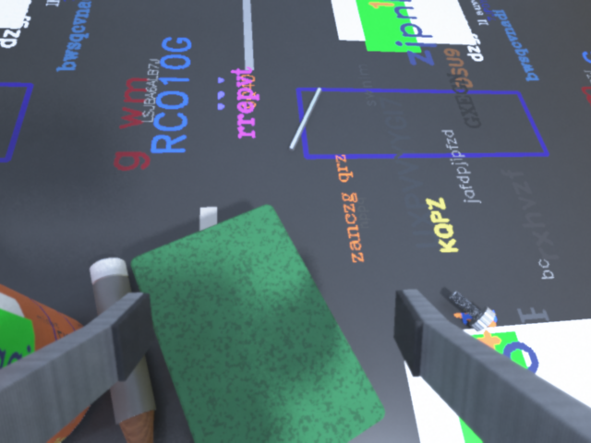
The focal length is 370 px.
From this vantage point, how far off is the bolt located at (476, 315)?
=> 20.4 centimeters
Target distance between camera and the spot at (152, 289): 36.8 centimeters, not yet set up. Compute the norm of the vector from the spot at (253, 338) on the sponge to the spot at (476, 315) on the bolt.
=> 12.6 centimeters
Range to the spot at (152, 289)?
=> 17 centimeters
